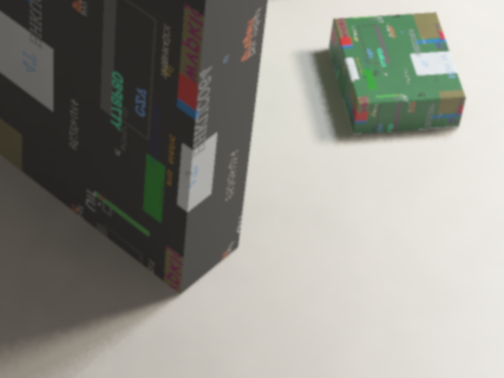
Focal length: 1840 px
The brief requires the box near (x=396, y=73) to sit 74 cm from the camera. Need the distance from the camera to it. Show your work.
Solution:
Real size ≈ 7.8 cm
Endpoints: (336, 76), (456, 68)
Apparent size = √((456 − 336)² + (76 − 68)²) = 120 px
Depth = focal length × real size ÷ apparent size = 1840 × 7.8 ÷ 120 = 119.6 cm
